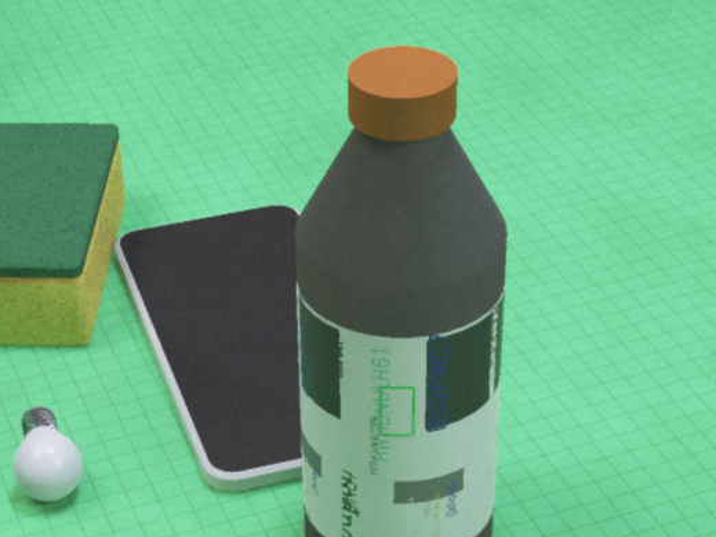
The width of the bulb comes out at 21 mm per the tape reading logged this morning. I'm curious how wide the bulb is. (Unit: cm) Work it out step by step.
Real size = 2.1 cm (from the question)
Answer: 2.1 cm
